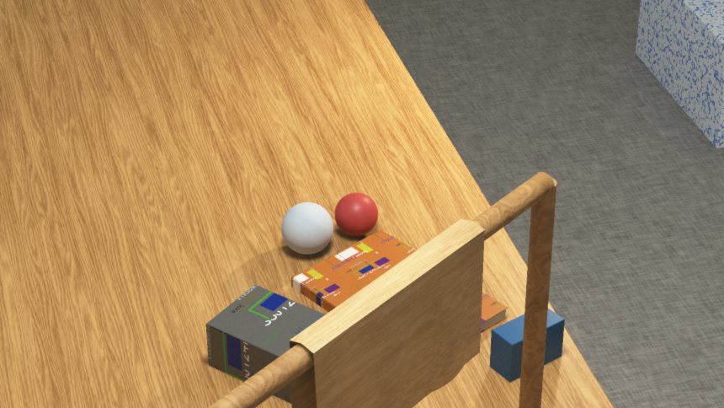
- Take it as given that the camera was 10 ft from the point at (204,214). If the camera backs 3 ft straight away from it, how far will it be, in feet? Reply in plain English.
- It works out to 13 ft.
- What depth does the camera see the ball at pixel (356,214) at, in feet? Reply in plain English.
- Depth: 9.7 ft.
